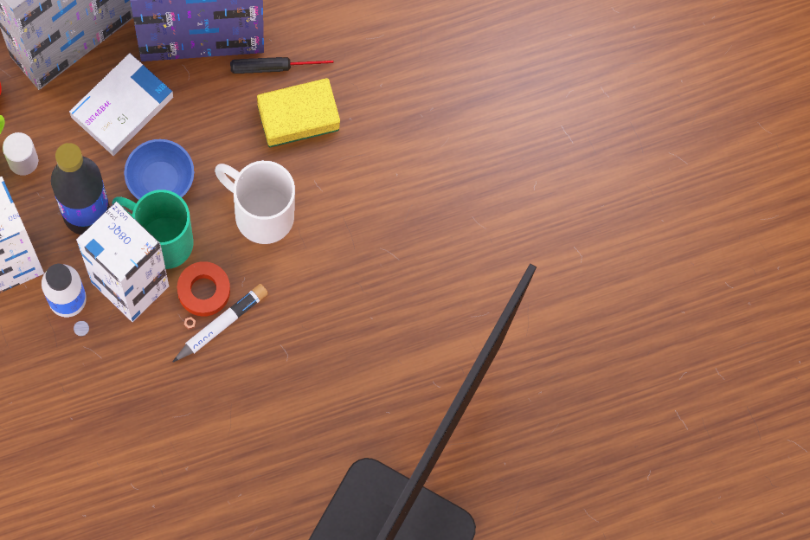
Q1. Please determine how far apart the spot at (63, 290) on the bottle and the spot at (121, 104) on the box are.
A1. Roughly 0.27 m

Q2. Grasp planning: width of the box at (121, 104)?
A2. Roughly 0.11 m

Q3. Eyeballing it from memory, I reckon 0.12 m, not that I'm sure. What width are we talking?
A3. Roughly 0.11 m

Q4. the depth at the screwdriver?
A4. Roughly 2.67 m

